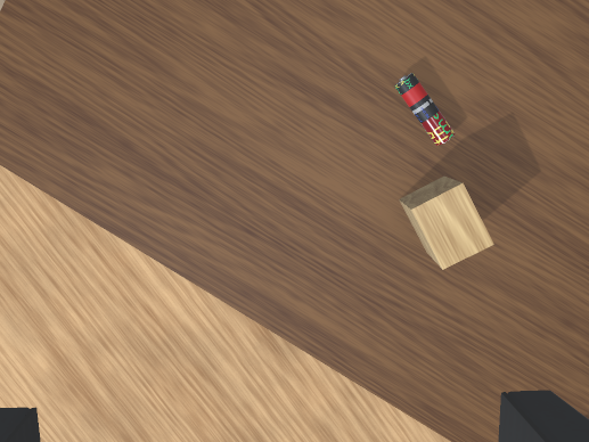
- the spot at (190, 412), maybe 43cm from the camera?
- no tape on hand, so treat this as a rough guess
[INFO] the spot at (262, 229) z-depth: 37cm
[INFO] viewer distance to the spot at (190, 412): 40cm
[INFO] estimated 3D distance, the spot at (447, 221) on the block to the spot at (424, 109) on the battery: 8cm
